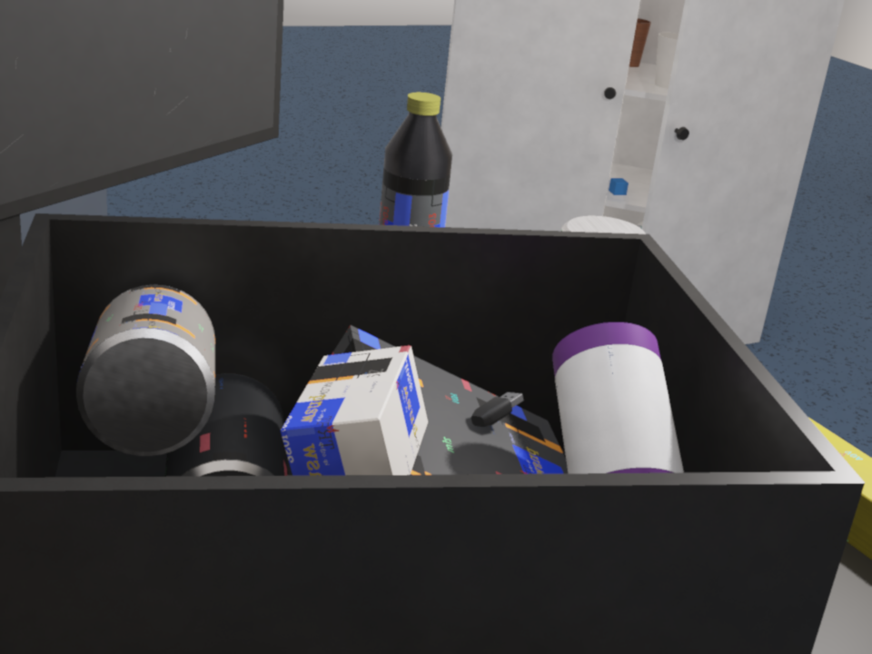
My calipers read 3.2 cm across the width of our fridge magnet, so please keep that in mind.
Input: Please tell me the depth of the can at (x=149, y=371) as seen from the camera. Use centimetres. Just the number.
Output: 62.2
